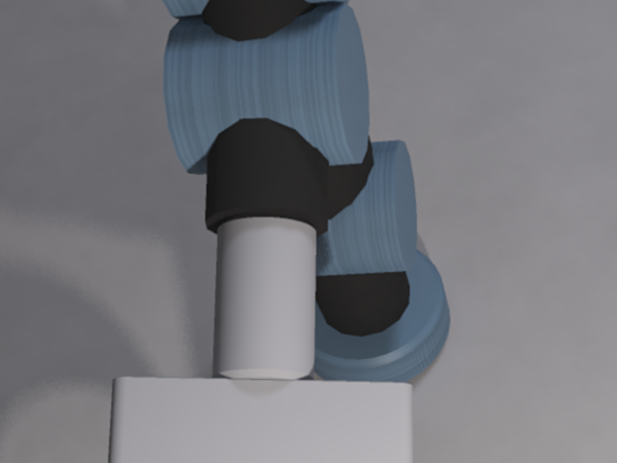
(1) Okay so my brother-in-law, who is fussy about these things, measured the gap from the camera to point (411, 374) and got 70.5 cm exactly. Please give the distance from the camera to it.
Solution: 70.5 cm
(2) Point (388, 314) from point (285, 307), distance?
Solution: 19.6 cm
